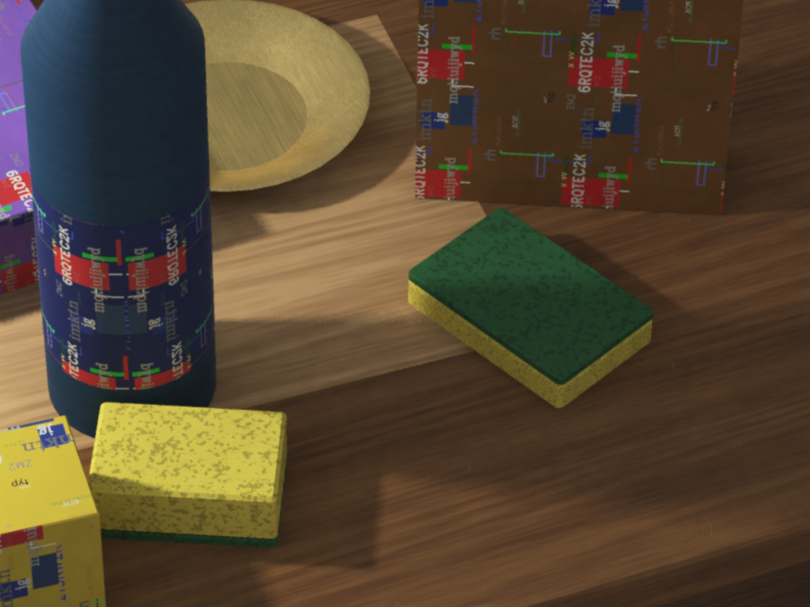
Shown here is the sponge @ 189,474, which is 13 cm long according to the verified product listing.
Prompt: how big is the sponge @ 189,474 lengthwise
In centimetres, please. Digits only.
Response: 13

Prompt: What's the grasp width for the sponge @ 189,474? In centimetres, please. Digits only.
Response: 9

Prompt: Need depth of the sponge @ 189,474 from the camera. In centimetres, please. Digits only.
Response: 240

